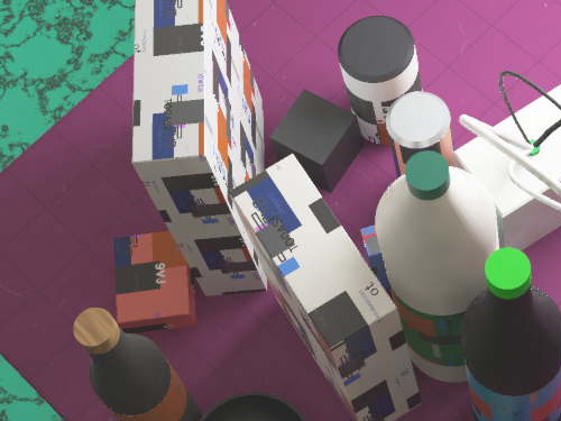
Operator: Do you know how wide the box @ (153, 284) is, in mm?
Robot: 68 mm.
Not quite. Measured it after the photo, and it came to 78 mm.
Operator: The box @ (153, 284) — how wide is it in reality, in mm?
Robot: 78 mm.
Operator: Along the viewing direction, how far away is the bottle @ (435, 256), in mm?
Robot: 1248 mm.
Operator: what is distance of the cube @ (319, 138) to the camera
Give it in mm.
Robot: 1555 mm.
